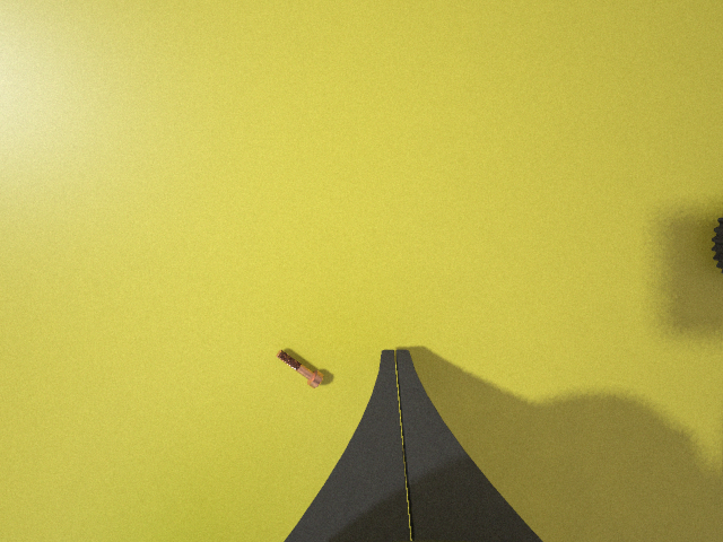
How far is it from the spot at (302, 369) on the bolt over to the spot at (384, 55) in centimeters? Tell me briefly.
~10.2 cm

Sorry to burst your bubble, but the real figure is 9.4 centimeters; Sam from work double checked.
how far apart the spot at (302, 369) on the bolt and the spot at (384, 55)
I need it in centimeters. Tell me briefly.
It comes to 9.4 cm.

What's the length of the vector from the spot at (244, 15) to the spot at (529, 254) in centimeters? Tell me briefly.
It comes to 10.7 cm.

